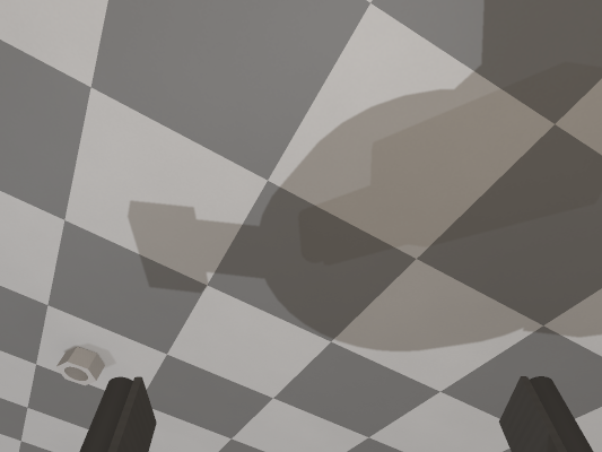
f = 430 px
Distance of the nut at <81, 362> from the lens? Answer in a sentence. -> The nut at <81, 362> sits 7.5 inches from the camera.
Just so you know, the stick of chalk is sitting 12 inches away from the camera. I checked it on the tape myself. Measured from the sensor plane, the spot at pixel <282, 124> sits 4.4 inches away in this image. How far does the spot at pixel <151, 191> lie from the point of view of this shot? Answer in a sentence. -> The scene depth at the spot at pixel <151, 191> is 5.1 inches.
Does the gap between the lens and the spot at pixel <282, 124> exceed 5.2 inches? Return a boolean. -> False
